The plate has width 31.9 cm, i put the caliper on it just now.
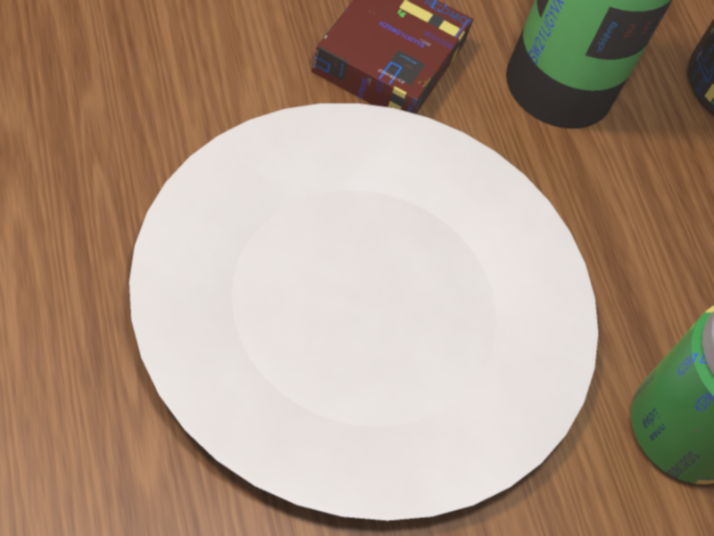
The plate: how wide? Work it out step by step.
Physical size ~ 31.9 cm (from the question)
So the width is 31.9 cm.
